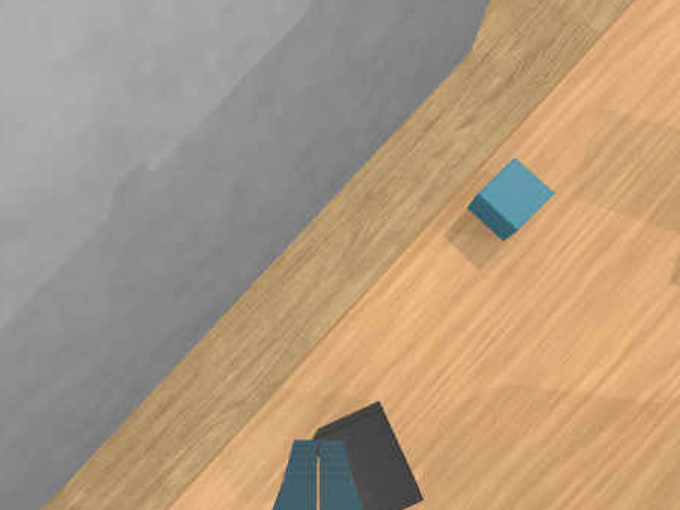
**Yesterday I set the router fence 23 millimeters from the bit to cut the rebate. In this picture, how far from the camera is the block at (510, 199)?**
226 millimeters

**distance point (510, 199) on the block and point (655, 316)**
88 millimeters

